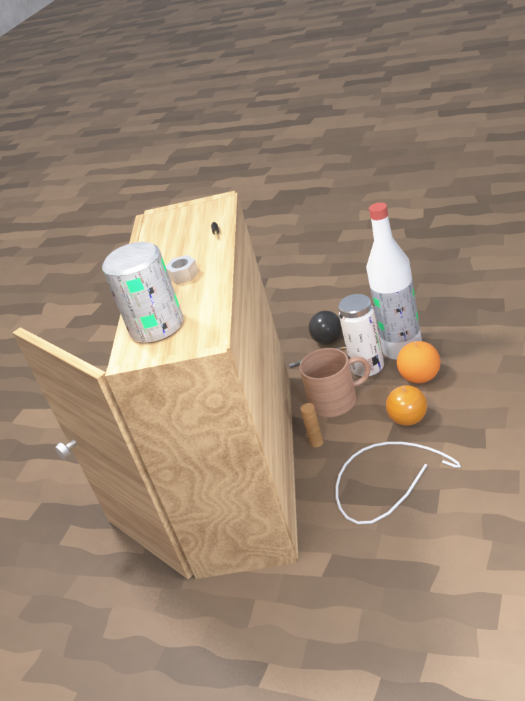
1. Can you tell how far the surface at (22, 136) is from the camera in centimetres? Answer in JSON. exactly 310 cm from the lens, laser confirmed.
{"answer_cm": 310}
